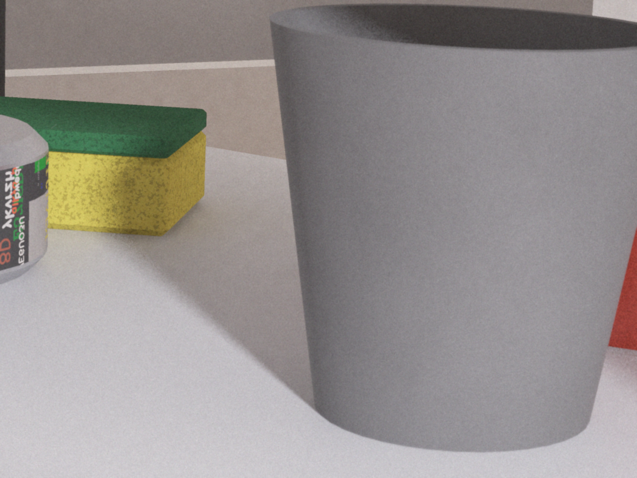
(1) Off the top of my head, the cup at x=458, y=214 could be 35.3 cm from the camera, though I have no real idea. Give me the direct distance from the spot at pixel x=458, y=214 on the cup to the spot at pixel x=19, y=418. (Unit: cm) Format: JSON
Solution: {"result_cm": 9.7}
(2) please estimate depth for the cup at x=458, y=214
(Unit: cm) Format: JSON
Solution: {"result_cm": 36.2}
